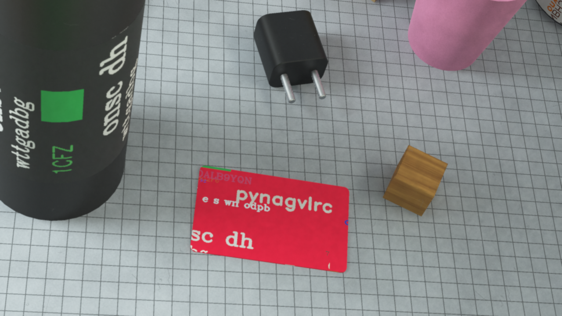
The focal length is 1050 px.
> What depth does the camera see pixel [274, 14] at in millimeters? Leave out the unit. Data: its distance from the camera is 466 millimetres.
466
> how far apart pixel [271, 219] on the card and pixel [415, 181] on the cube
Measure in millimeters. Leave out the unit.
62
